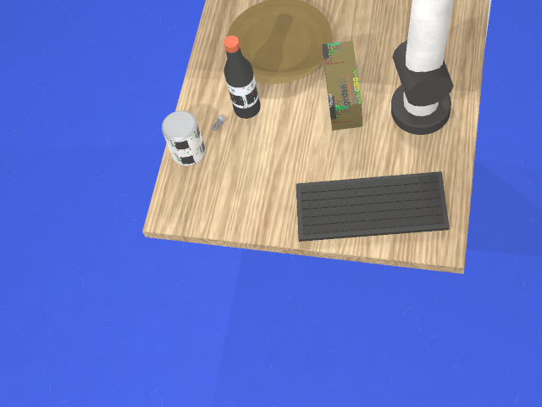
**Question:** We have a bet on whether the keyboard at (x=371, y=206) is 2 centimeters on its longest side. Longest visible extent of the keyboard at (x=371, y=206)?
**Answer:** 30 centimeters

